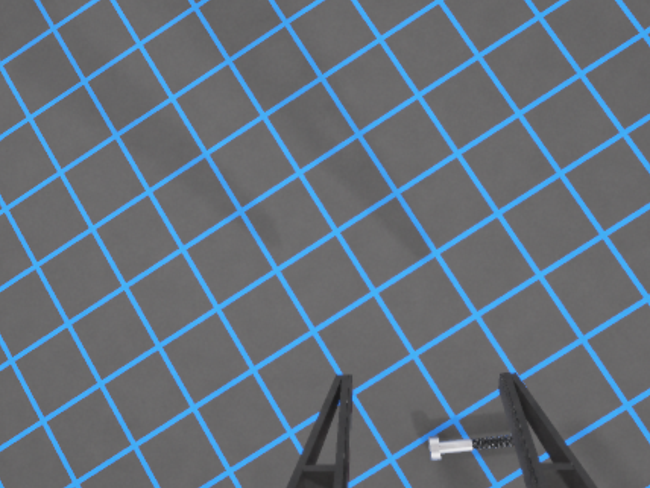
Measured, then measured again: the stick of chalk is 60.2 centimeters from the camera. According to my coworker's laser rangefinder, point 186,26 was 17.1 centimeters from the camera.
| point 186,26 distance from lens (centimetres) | 17.1 |
